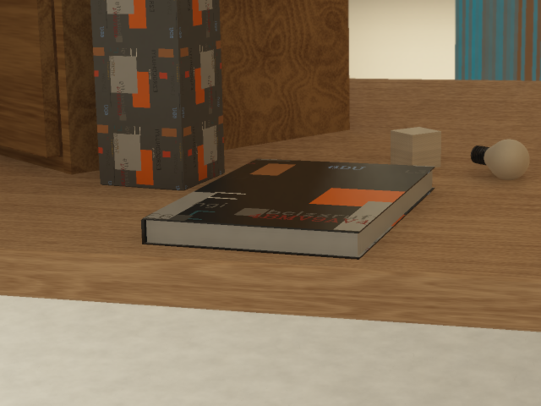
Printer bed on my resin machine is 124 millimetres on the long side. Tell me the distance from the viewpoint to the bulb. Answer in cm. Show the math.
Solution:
Actual size: about 2.7 cm
Endpoints: (500, 140), (500, 178)
Size in pixels = 178 - 140 = 38 px
Focal length: about 1250 px
Distance from the camera = focal length * actual size / size in pixels = 1250 * 2.7 / 38 = 88.8 cm
